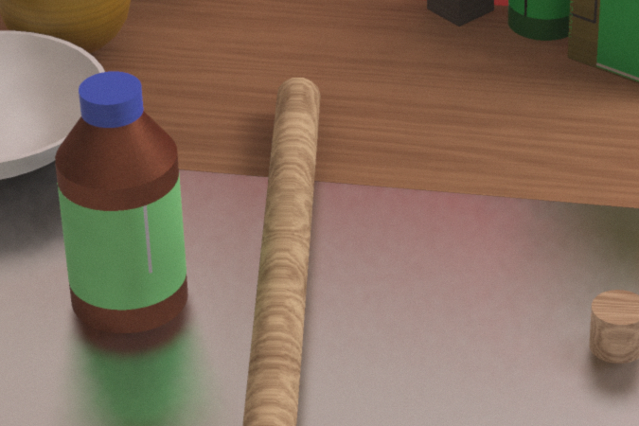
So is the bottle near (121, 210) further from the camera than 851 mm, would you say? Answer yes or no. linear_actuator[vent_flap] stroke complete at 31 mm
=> yes
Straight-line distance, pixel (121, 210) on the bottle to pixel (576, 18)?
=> The distance is about 353 mm.
